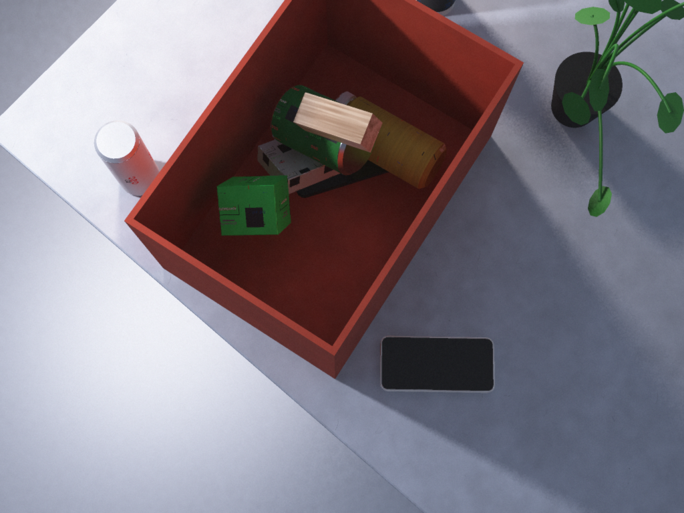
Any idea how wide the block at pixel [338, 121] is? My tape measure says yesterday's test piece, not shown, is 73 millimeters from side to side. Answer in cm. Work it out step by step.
Depth ≈ 100.8 cm
Endpoints: (332, 139), (343, 104)
Size in pixels = sqrt((343 - 332)^2 + (139 - 104)^2) = 37 px
Focal length ≈ 920 px
Real size = depth * size in pixels / focal length = 100.8 * 37 / 920 = 4.1 cm
